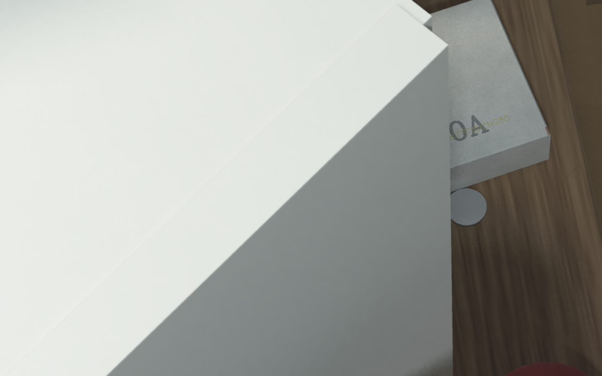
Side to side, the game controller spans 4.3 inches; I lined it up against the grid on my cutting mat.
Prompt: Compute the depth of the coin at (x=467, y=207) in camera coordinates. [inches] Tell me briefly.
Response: Somewhere near 37.5 inches.

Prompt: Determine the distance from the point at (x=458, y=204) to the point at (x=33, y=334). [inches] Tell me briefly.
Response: Straight line: 20 inches.

